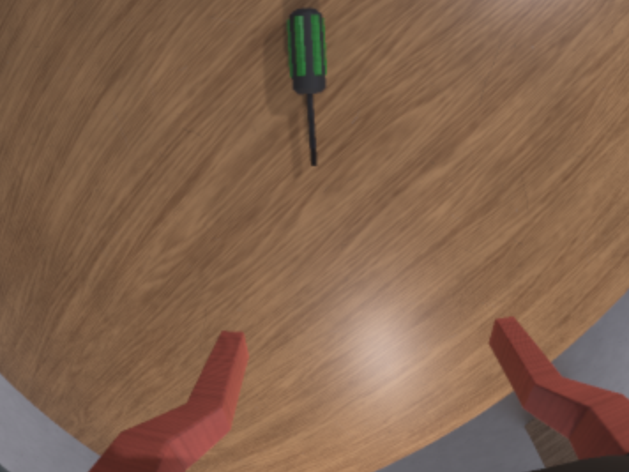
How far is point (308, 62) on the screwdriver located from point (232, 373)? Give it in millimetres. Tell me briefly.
The Euclidean distance from point (308, 62) on the screwdriver to point (232, 373) measures 152 mm.
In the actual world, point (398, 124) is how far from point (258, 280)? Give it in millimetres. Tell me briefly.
Going straight from point (398, 124) to point (258, 280) covers 138 mm.
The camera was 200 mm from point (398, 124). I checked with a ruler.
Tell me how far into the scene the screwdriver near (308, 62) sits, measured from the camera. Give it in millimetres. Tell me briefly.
The depth of the screwdriver near (308, 62) is 170 mm.
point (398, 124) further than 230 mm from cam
No.
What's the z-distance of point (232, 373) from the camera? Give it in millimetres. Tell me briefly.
The distance between the lens and point (232, 373) is 79 mm.
